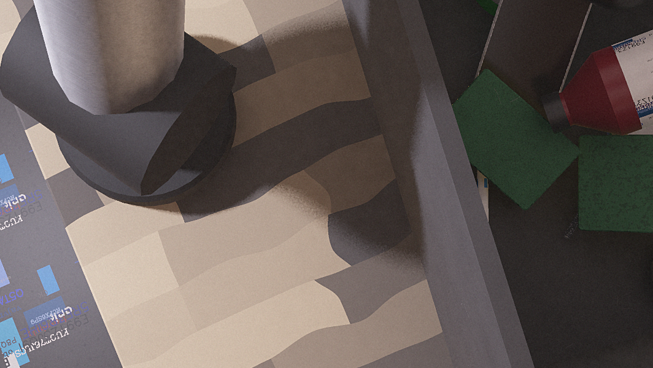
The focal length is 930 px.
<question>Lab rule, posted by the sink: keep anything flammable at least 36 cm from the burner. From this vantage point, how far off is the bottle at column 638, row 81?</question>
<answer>64.7 cm</answer>
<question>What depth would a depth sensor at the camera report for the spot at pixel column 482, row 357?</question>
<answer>60.1 cm</answer>
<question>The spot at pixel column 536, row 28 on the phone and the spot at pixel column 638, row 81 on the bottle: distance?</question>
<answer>11.4 cm</answer>
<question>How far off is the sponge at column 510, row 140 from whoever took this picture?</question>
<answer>71.5 cm</answer>
